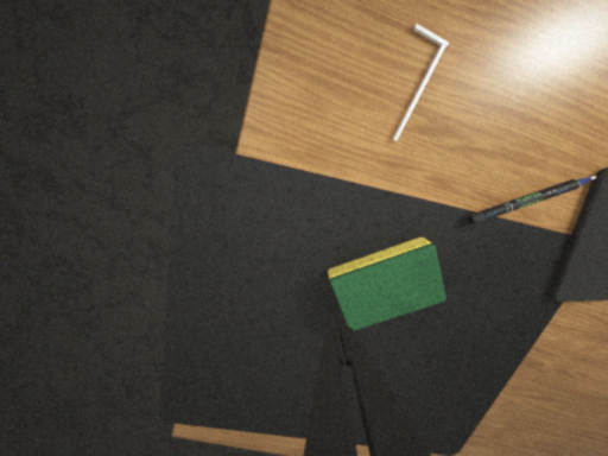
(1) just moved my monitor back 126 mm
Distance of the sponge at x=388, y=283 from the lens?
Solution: 240 mm
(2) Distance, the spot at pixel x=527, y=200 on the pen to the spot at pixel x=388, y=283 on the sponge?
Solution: 160 mm
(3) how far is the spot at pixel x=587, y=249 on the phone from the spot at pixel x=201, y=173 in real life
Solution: 418 mm
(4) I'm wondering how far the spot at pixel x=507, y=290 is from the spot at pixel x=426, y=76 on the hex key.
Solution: 259 mm
